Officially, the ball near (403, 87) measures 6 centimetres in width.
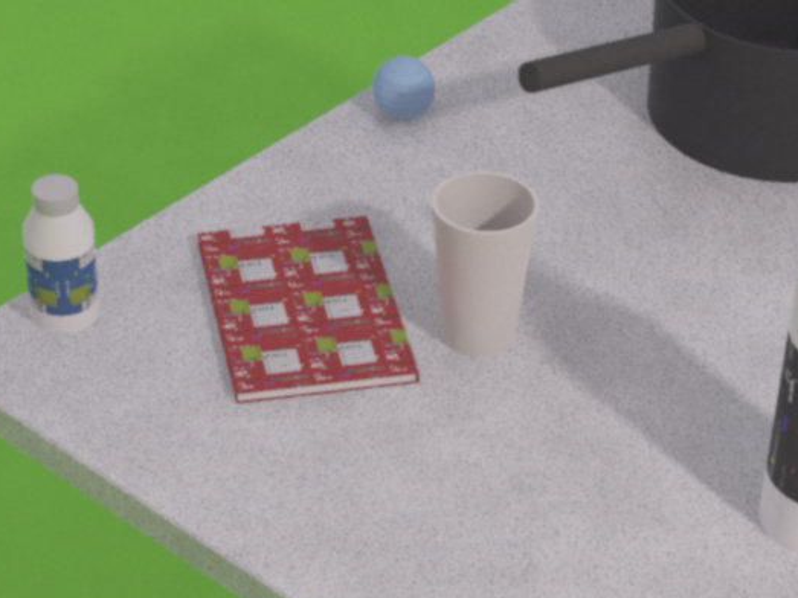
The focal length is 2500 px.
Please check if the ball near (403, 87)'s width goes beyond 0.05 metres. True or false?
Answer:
True
